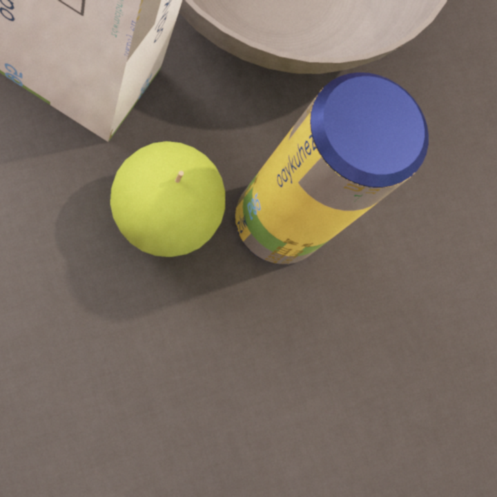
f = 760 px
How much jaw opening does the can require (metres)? 0.052 m
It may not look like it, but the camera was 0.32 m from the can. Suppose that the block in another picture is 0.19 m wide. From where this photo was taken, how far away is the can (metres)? 0.32 m
